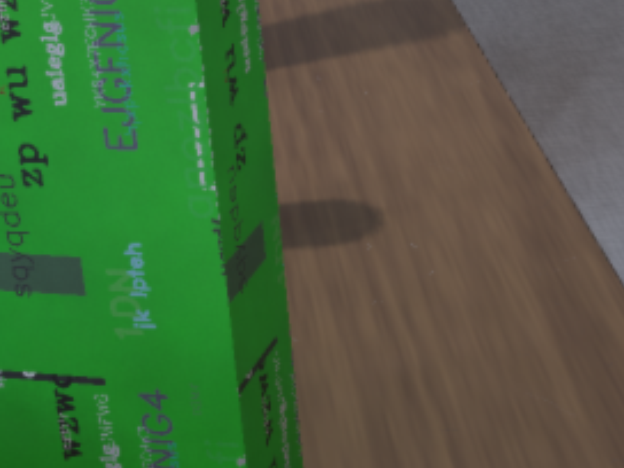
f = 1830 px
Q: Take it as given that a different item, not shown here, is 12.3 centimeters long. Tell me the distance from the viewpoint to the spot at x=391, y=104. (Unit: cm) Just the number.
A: 76.9
